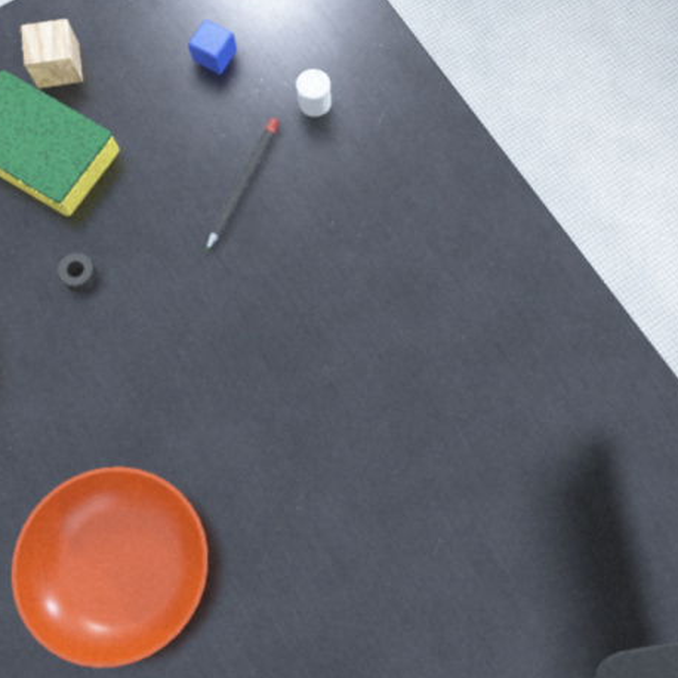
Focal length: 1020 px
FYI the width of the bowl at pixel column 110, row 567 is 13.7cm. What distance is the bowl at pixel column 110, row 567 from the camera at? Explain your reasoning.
Real span ~ 13.7 cm (as stated)
Opposite edges: (12, 567), (206, 567)
Span in the image = 206 - 12 = 194 px
Depth = focal length * real span / span in the image = 1020 * 13.7 / 194 = 72.0 cm
